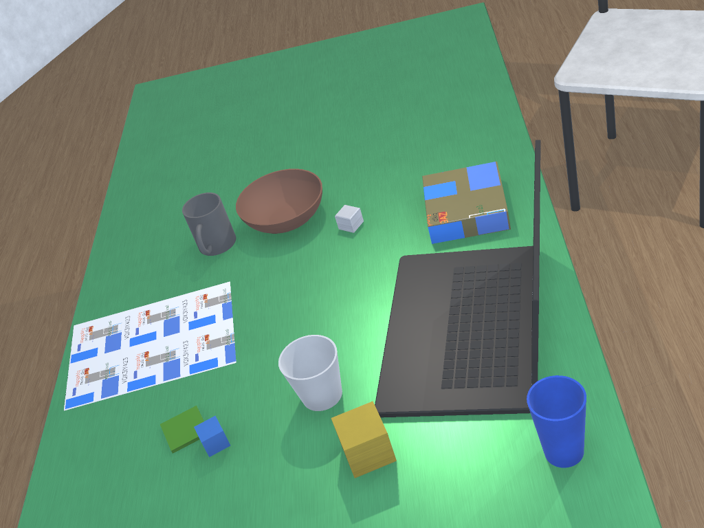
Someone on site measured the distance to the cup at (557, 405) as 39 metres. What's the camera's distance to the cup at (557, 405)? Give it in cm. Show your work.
39 metres can't be right, so I'll go by the picture.
Physical span: about 6.5 cm
Endpoints: (533, 421), (585, 421)
Apparent span = 585 - 533 = 52 px
Focal length: about 950 px
Depth = focal length * physical span / apparent span = 950 * 6.5 / 52 = 118.8 cm
